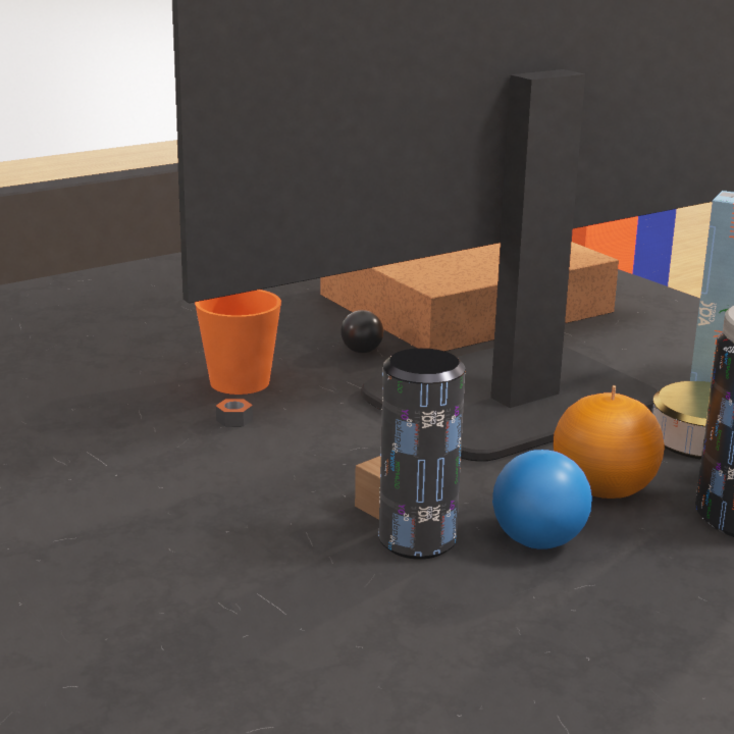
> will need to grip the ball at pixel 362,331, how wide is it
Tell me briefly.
It's about 3.8 cm across.
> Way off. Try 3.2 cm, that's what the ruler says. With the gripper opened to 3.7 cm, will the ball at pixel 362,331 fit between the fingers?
Yes
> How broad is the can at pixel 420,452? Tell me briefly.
4.3 cm wide.
